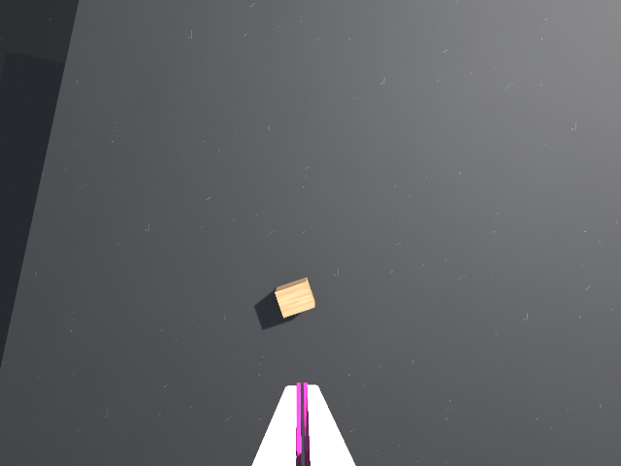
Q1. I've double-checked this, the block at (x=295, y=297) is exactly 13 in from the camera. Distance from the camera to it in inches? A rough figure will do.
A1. 13 in

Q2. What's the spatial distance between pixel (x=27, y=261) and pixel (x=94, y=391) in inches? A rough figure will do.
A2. 6 in

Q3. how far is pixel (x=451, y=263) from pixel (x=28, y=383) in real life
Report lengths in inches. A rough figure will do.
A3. 17 in

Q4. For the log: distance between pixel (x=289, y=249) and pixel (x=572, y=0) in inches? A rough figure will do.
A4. 14 in

